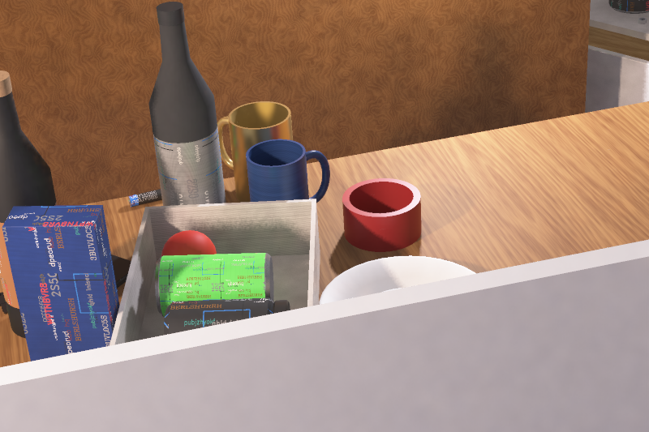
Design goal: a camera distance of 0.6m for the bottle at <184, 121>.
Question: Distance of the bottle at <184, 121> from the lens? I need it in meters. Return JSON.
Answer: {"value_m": 1.47}

